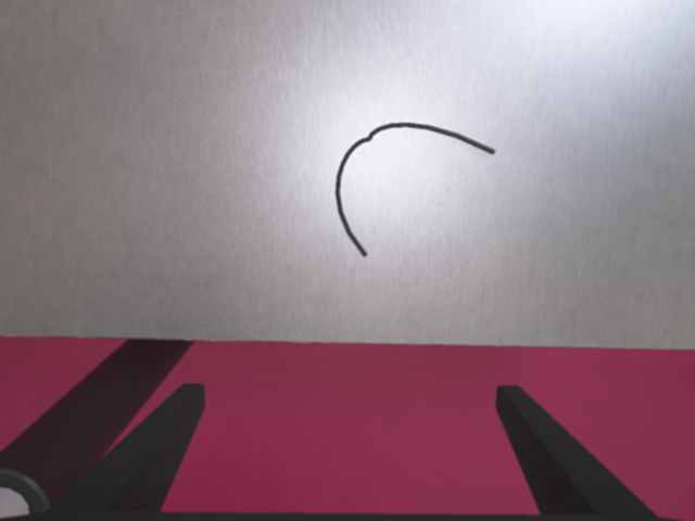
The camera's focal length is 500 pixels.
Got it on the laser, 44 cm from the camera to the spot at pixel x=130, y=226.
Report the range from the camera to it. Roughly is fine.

44 cm

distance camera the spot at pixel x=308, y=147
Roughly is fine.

42 cm

